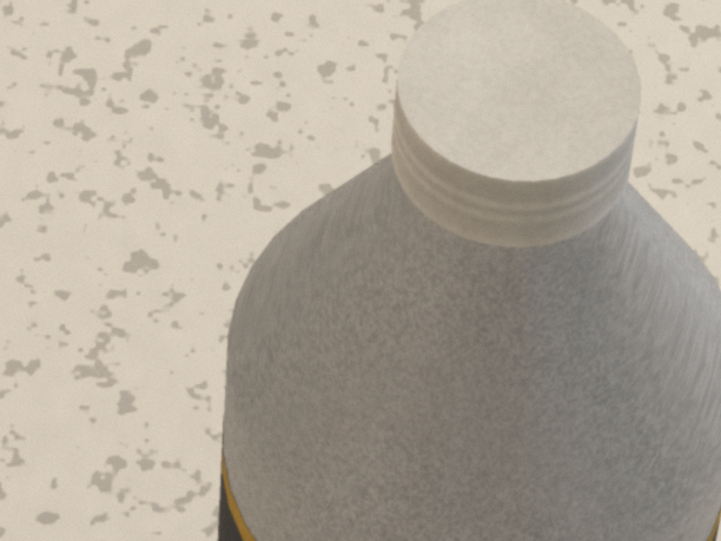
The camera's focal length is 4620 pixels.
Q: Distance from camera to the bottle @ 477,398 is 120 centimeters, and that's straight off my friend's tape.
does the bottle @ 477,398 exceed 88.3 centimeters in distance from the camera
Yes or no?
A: yes
